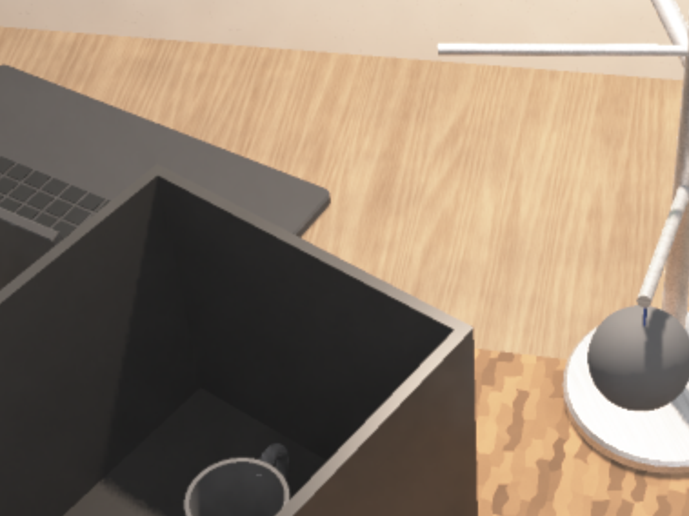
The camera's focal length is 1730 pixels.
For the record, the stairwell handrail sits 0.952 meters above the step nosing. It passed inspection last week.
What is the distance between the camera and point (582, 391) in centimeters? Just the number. 127.1
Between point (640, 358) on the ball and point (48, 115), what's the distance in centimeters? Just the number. 69.2
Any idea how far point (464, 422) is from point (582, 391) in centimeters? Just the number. 20.2
